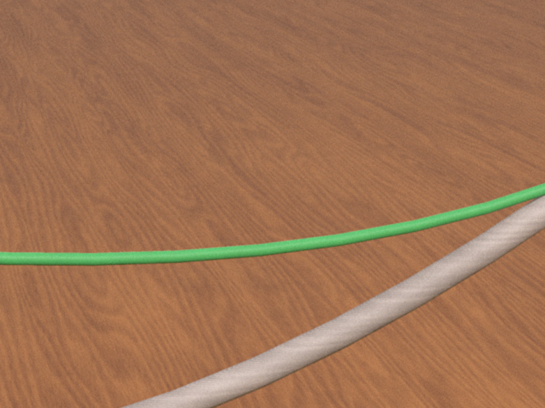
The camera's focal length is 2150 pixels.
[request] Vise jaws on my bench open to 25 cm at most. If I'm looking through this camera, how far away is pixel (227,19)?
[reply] 333 cm.
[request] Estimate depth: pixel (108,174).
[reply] 202 cm.
